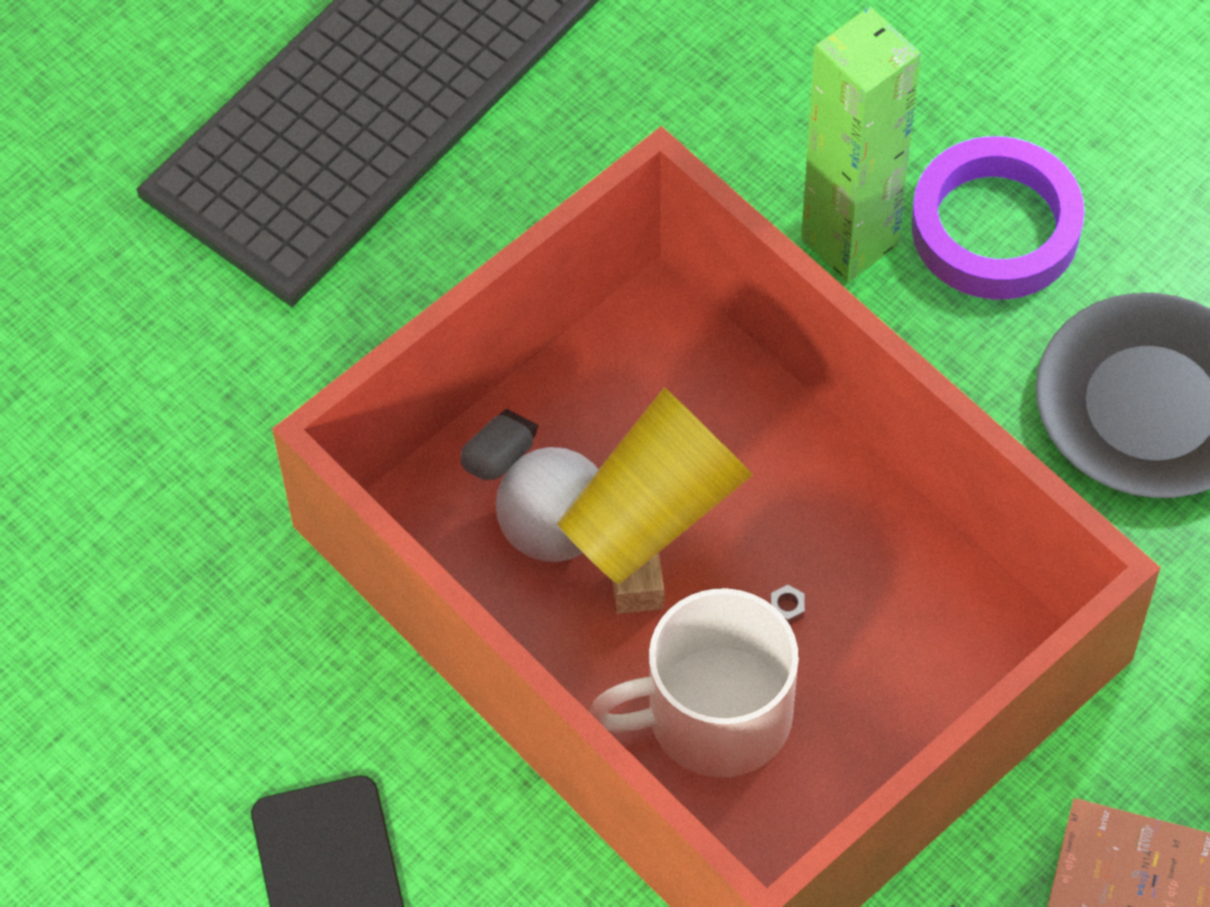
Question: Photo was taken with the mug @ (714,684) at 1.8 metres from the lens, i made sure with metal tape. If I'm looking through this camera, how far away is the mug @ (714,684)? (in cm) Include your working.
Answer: Distance from the camera ~ 180.0 cm (from the question)
No estimate is needed, so the answer is 180.0 cm.
